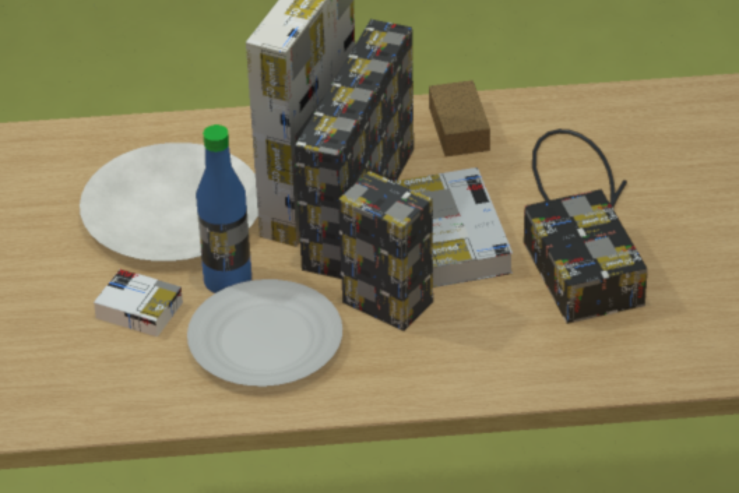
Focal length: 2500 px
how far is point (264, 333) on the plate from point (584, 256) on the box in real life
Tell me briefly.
~0.4 m

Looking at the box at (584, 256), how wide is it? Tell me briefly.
About 0.11 m across.

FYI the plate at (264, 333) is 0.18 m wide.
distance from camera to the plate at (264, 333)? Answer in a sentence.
It's 2.94 m away.

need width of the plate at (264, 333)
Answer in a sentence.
You said it's 0.18 m.

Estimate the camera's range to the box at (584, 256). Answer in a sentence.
The depth is 2.95 m.

